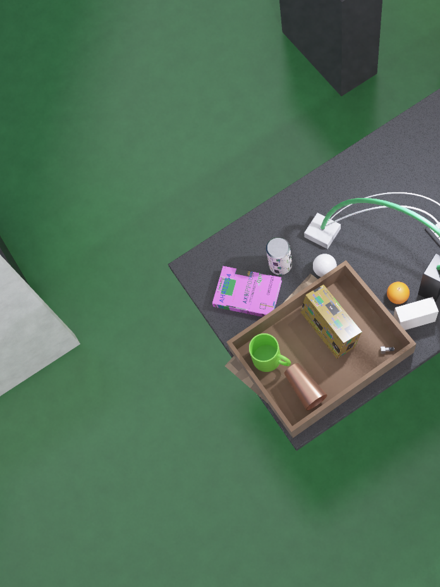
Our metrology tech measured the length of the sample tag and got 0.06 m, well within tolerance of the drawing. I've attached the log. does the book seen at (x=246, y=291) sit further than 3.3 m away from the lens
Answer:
No
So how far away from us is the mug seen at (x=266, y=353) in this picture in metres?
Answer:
About 2.2 m
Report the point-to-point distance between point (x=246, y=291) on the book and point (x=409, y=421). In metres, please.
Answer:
About 1.1 m
